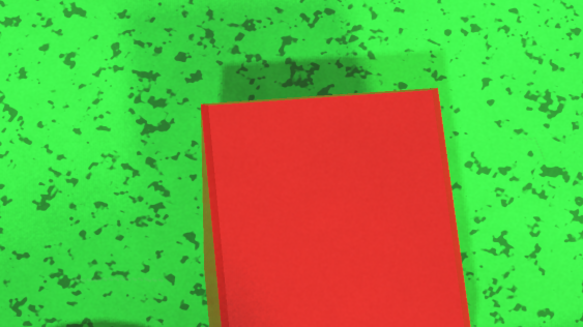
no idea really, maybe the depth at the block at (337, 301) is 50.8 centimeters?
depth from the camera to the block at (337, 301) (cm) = 61.9
